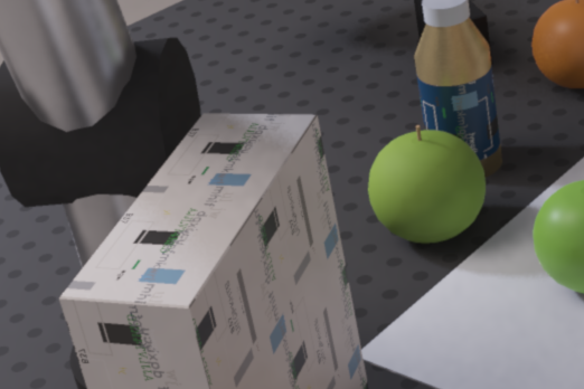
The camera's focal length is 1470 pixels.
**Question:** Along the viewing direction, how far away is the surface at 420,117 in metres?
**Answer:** approximately 1.123 m

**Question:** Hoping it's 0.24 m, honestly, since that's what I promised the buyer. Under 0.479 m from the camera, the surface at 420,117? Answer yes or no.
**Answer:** no

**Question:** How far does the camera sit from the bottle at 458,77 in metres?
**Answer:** approximately 0.99 m

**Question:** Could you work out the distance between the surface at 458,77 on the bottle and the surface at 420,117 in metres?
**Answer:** approximately 0.135 m

